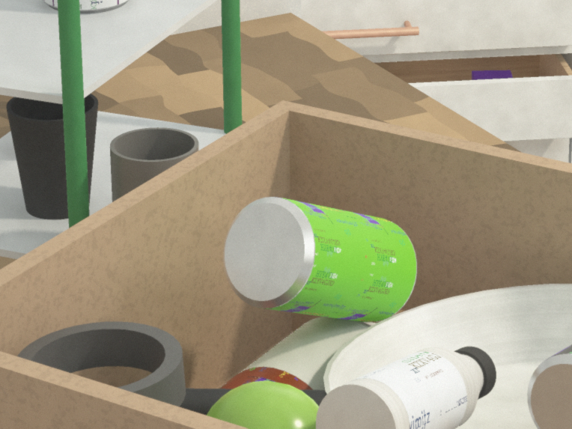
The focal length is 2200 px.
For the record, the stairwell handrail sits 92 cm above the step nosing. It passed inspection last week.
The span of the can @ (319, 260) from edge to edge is 6.5 cm.
